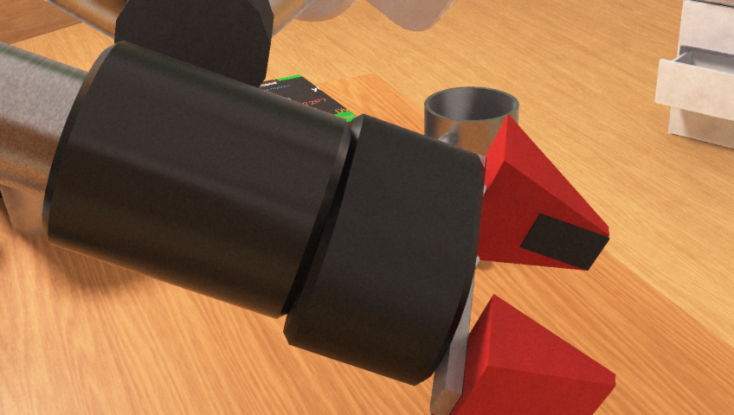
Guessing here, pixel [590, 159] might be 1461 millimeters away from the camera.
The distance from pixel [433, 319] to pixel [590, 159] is 2385 millimeters.
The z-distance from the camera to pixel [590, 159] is 2607 millimeters.
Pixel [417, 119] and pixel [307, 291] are 630 millimeters apart.
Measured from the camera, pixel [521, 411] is 298 millimeters away.
